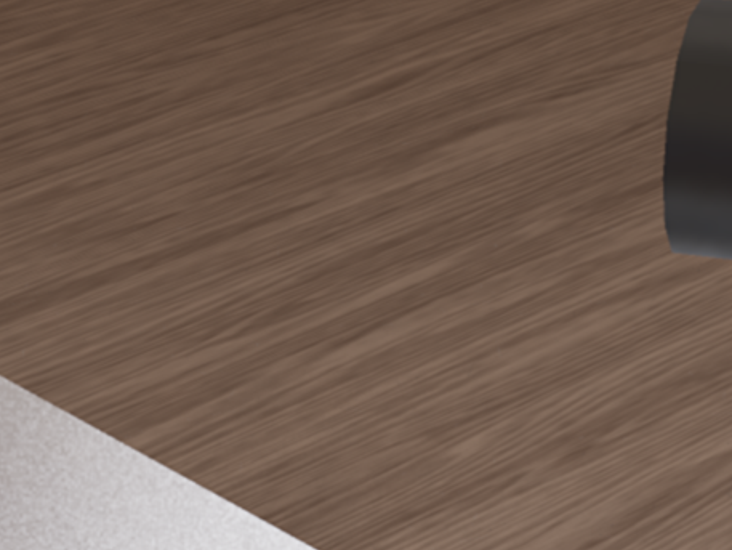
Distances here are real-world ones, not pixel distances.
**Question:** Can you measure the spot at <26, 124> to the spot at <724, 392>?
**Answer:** About 1.216 meters.

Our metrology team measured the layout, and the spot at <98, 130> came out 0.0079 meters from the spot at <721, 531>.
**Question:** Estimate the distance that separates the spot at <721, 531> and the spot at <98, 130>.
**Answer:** I think there's been a mix-up: it looks like 1.343 meters, not 0.0079 meters.

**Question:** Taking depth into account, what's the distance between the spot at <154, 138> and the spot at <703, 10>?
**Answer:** About 3.024 meters.

